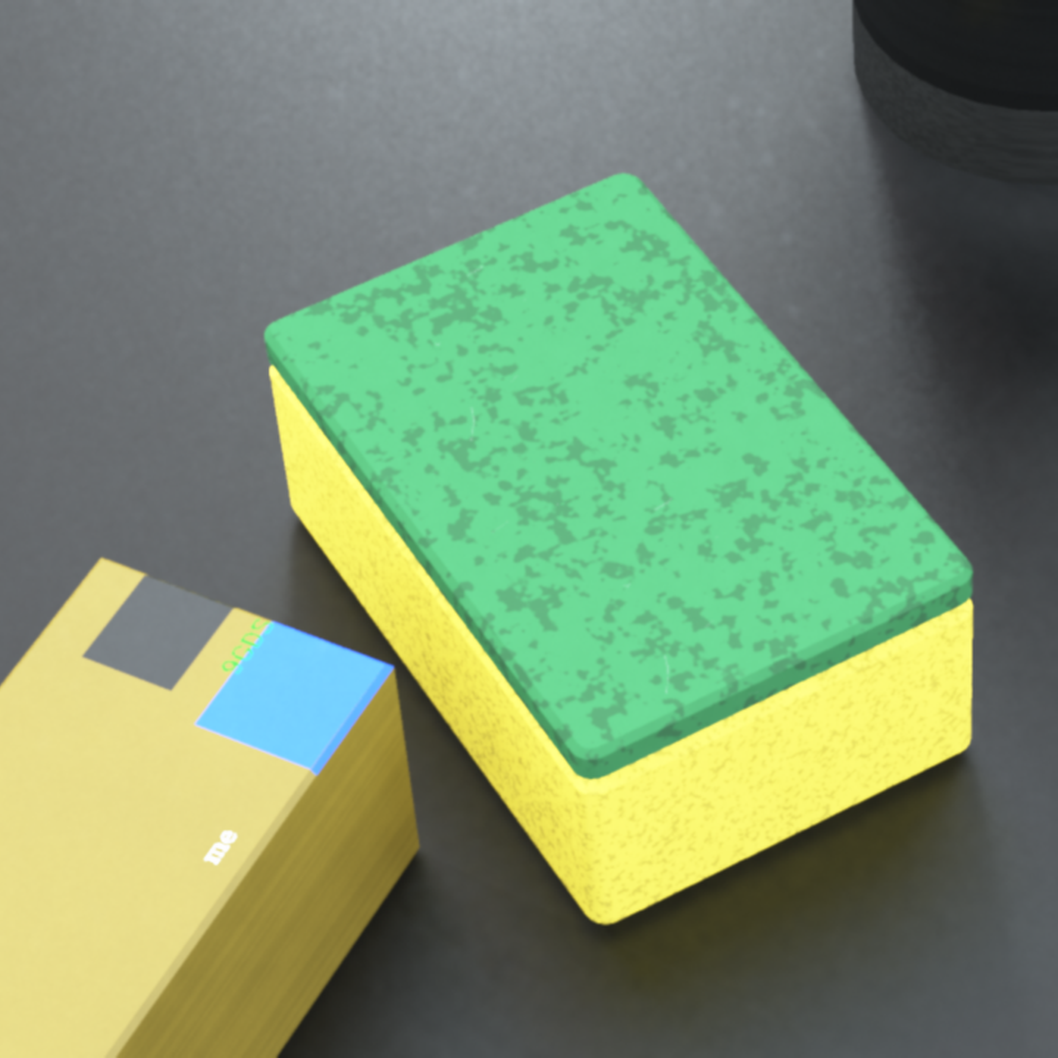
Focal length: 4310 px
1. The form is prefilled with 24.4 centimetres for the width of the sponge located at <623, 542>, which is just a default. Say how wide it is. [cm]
Around 6.7 centimetres, I'd say.
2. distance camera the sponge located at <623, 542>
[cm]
About 55.6 centimetres from the camera.
